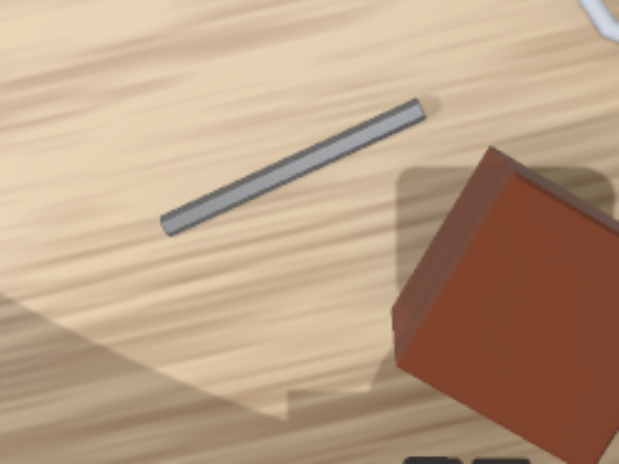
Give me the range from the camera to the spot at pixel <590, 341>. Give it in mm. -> 267 millimetres
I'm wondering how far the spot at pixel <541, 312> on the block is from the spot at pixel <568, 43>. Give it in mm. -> 85 millimetres
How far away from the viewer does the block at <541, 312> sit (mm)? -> 266 millimetres
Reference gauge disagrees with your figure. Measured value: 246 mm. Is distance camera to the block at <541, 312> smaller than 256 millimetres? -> Yes
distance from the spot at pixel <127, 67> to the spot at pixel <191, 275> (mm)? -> 57 millimetres
